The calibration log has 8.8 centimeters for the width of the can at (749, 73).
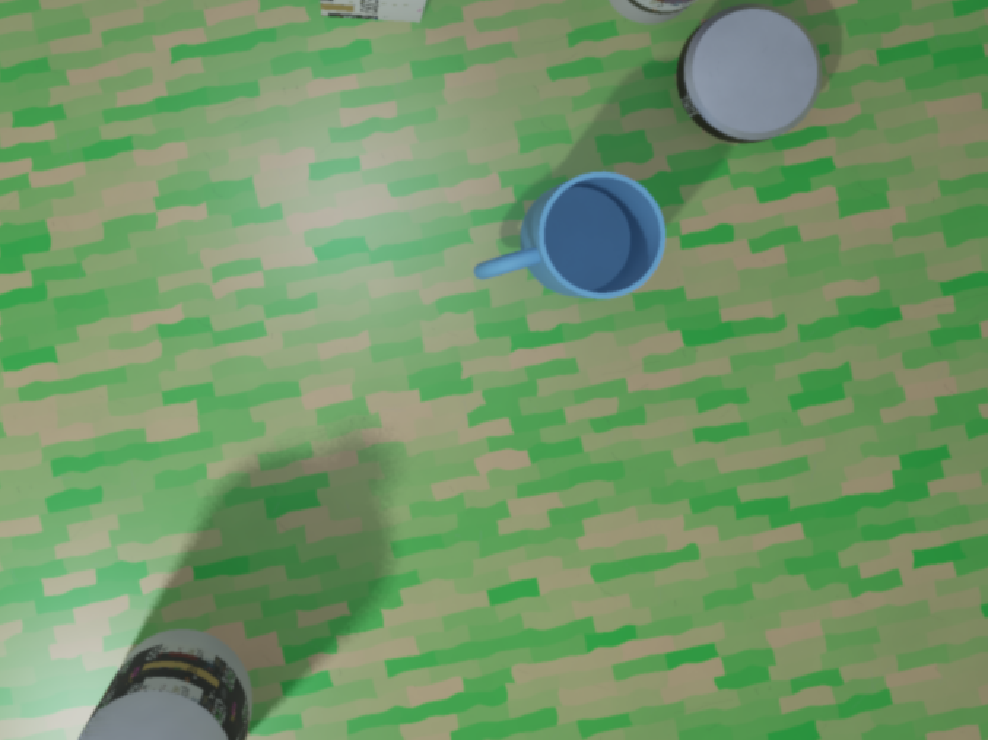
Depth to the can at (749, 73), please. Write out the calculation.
Physical span = 8.8 cm (given)
Opposite edges: (698, 125), (799, 24)
Span in pixels = √((799 − 698)² + (125 − 24)²) = 143 px
Focal length ≈ 1650 px
Depth = focal length × physical span ÷ span in pixels = 1650 × 8.8 ÷ 143 = 101.5 cm
